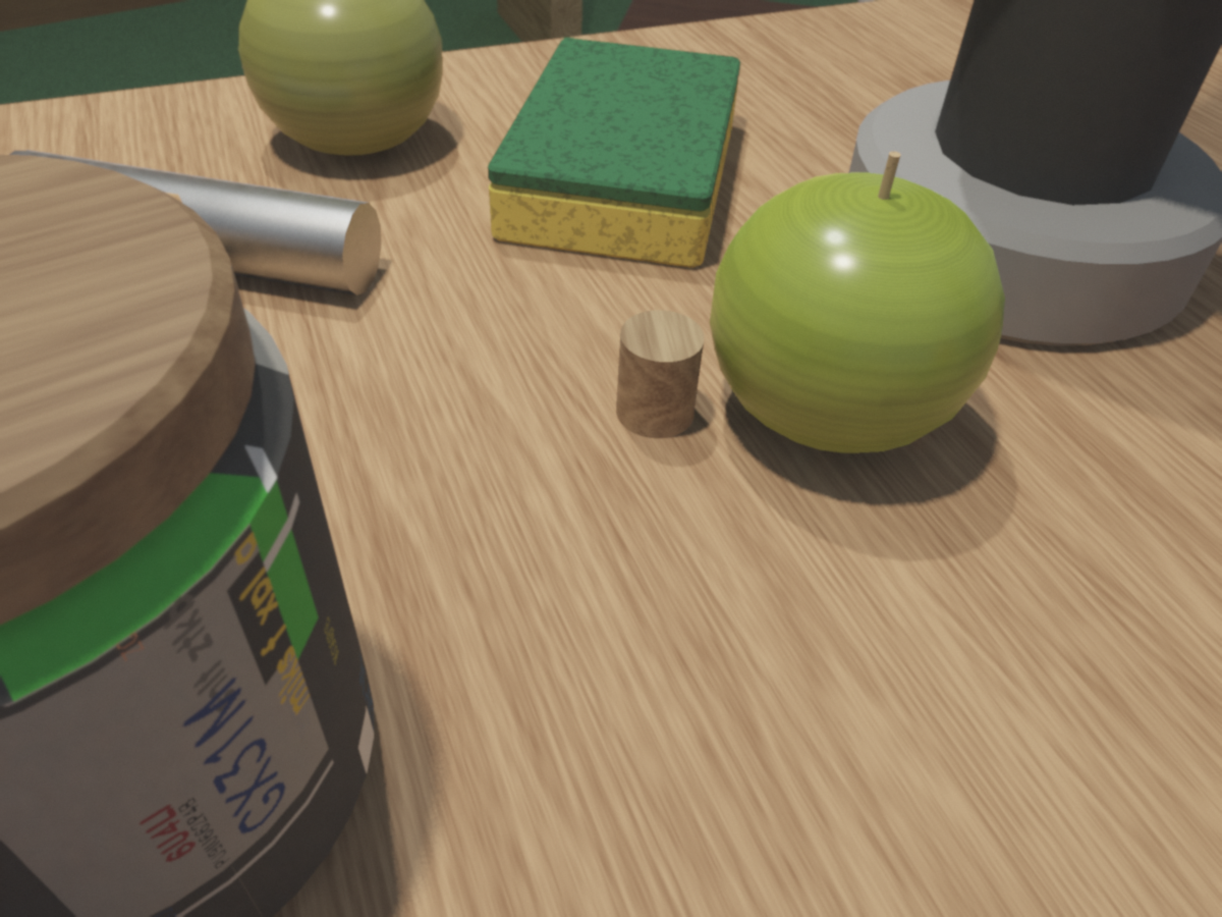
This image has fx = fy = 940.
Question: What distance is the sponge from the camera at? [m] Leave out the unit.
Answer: 0.3

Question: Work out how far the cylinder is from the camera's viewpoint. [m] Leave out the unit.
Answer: 0.23

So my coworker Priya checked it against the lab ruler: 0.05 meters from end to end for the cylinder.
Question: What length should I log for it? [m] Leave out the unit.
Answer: 0.05

